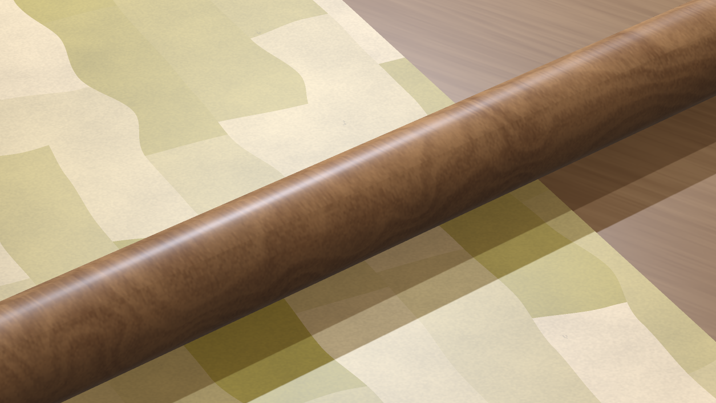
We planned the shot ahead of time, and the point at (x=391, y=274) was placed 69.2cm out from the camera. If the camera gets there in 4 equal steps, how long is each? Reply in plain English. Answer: That comes to 17.3cm.
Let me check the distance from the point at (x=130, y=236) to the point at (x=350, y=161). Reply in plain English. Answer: Straight line: 6.7cm.
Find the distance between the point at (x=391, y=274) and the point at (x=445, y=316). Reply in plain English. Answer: 2.4cm
